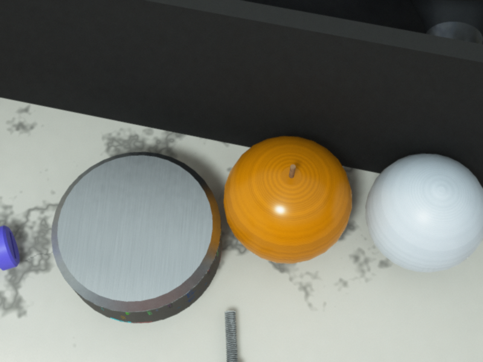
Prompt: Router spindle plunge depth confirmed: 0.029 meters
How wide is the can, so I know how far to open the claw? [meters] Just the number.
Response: 0.08

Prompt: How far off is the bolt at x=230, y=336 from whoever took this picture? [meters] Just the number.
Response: 0.35

